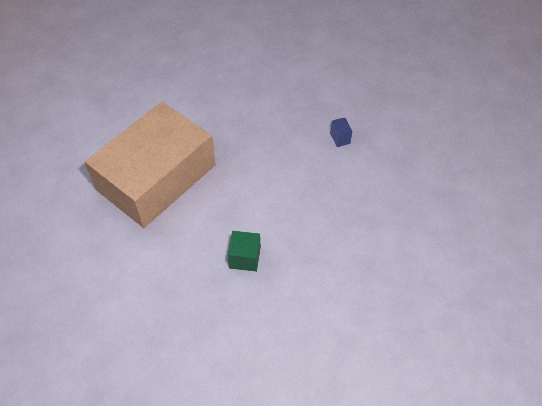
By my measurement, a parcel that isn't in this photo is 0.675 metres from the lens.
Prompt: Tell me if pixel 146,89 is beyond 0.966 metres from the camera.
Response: yes

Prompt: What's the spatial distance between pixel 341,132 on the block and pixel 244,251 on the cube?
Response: 0.341 metres

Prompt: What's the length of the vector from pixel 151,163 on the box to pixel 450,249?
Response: 0.577 metres

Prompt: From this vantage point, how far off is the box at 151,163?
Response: 1.13 metres

